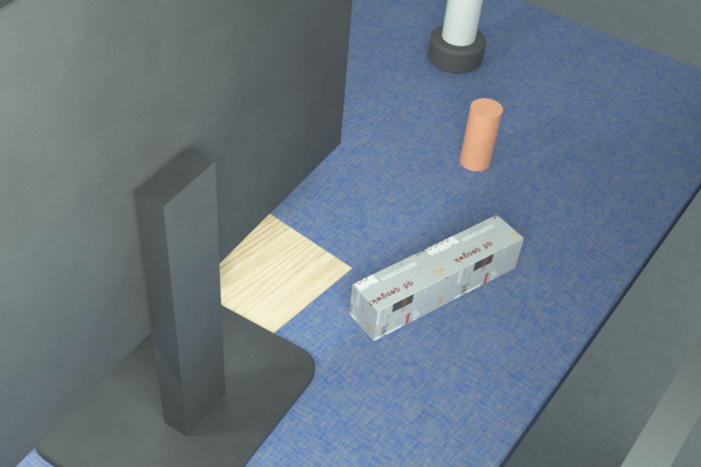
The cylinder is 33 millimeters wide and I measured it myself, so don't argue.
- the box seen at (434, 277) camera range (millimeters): 818
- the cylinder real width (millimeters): 33
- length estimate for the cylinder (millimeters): 82
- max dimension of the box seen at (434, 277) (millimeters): 181
